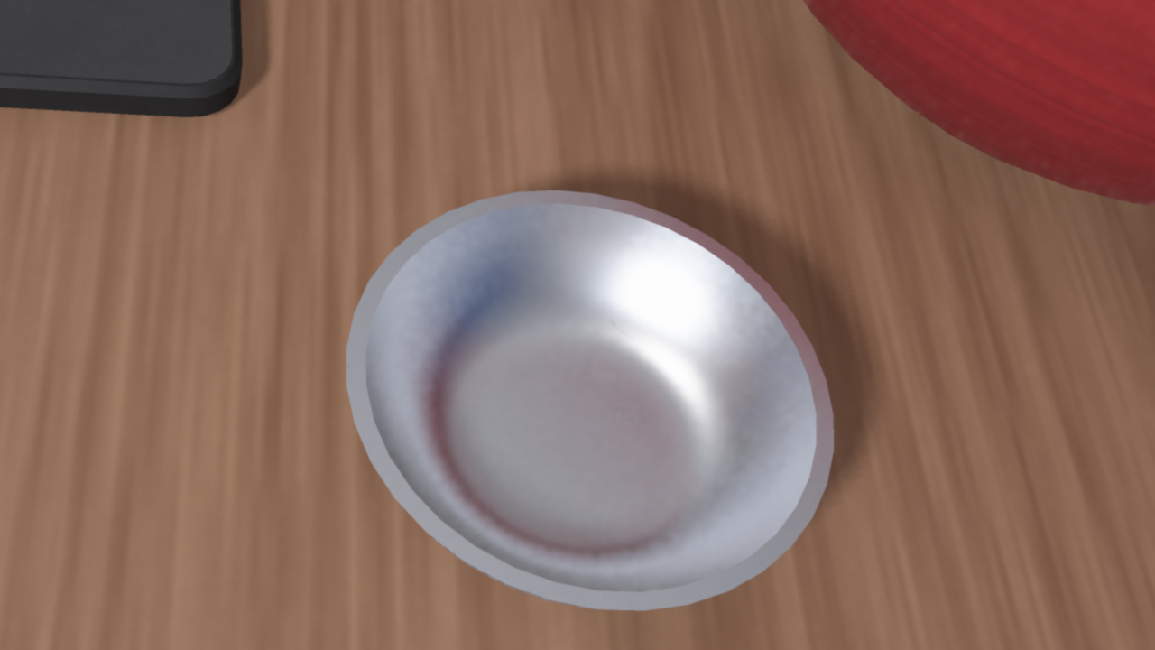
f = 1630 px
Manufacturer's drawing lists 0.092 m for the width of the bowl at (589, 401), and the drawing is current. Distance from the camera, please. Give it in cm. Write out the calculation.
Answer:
Physical size = 9.2 cm (as stated)
Opposite edges: (365, 289), (813, 513)
Size in the image = sqrt((813 - 365)**2 + (513 - 289)**2) = 501 px
Distance from the camera = focal length * physical size / size in the image = 1630 * 9.2 / 501 = 29.9 cm
